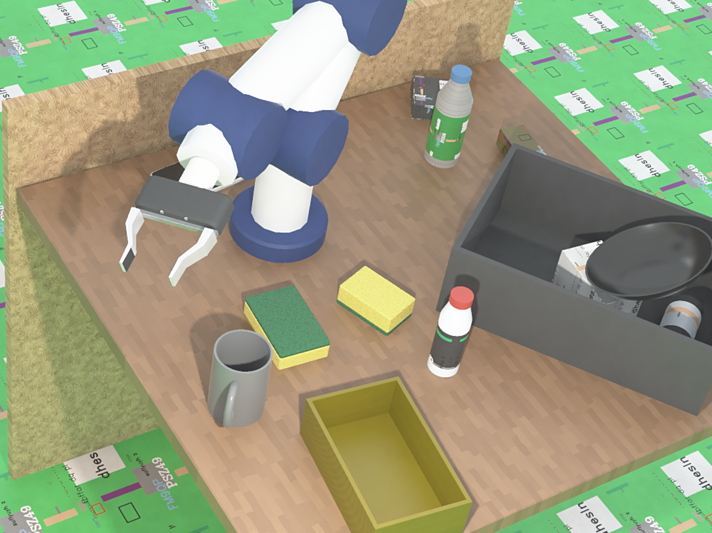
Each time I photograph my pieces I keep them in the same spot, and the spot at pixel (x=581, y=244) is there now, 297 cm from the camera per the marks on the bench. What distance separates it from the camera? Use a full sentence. The distance from the camera to the spot at pixel (x=581, y=244) is 297 cm.
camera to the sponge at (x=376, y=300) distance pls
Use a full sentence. The sponge at (x=376, y=300) sits 272 cm from the camera.
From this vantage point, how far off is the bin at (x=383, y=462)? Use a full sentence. The distance from the camera to the bin at (x=383, y=462) is 252 cm.
